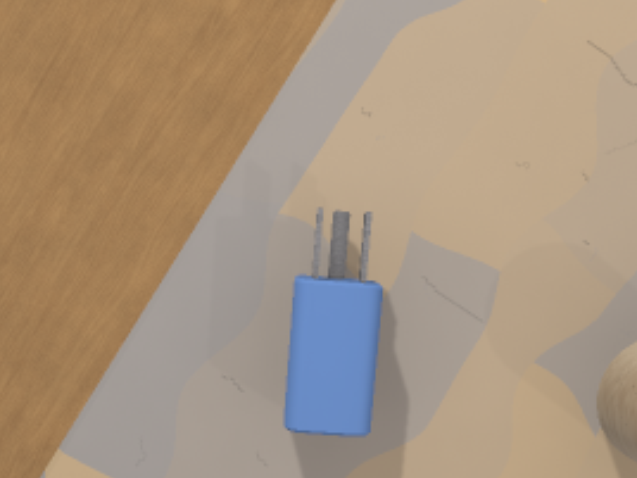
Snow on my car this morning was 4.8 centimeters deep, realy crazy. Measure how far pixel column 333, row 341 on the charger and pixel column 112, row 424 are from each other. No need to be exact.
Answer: 7 centimeters.
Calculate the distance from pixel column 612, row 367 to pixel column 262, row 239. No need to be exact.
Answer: 11 centimeters.
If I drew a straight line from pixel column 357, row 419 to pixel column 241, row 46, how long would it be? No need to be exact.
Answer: 101 centimeters.
